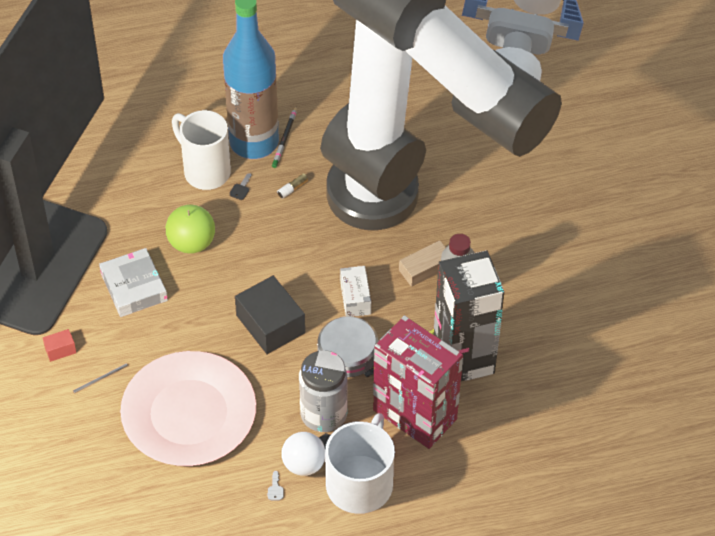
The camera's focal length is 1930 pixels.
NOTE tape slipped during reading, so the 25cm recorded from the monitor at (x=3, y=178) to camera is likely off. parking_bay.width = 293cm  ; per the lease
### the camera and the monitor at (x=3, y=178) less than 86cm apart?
No.

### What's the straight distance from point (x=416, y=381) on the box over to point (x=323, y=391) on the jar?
They're about 13cm apart.

